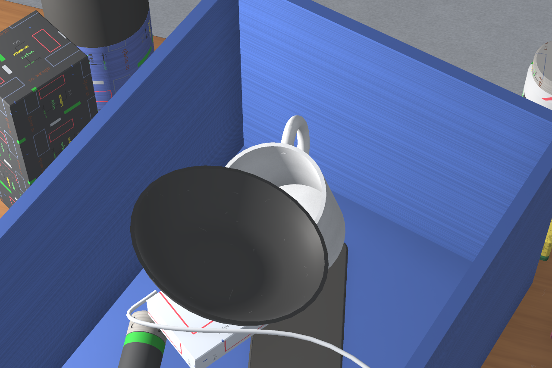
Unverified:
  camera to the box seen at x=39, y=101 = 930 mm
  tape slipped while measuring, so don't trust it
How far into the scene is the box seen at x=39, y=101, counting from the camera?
1007 mm
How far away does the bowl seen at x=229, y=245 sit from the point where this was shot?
951 mm
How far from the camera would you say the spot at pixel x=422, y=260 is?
1130 mm
